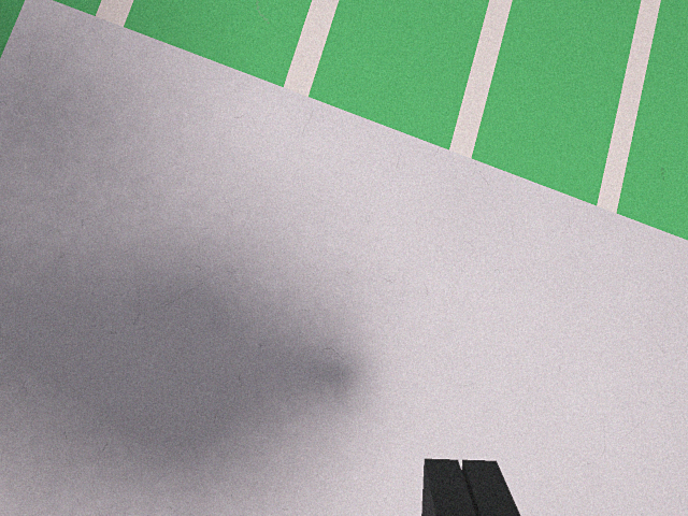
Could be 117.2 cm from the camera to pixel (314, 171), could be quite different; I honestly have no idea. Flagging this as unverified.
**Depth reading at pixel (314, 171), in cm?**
Roughly 16.5 centimeters.

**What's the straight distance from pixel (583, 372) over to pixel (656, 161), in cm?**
Roughly 8 centimeters.

